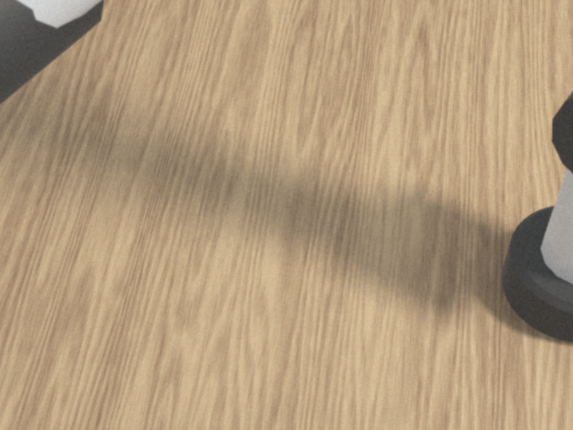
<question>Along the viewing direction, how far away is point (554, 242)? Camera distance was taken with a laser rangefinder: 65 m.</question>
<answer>Roughly 65.3 cm. The 65 m figure must have the wrong number or unit.</answer>
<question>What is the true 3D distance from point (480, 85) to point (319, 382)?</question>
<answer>27.8 cm</answer>
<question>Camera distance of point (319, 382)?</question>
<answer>65 cm</answer>
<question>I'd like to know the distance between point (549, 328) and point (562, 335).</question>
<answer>0.8 cm</answer>
